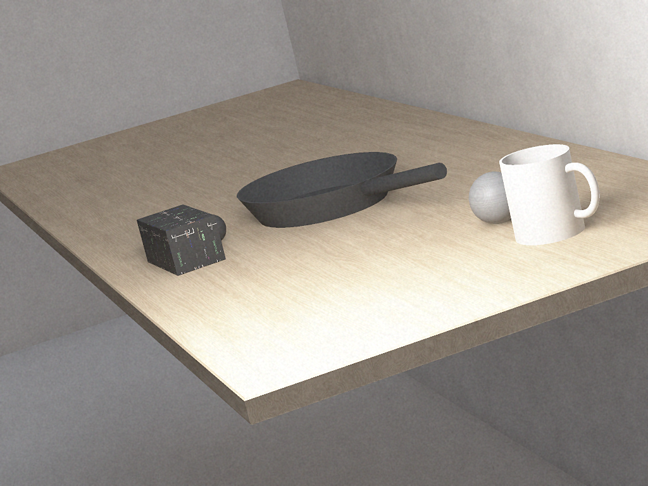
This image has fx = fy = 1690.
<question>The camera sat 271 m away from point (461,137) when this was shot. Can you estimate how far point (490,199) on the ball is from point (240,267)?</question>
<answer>35 centimetres or so.</answer>
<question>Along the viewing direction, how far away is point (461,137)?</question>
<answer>I think there's been a mix-up: it looks like 271 centimetres, not 271 m.</answer>
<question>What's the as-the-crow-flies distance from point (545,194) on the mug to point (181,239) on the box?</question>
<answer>Straight line: 53 centimetres.</answer>
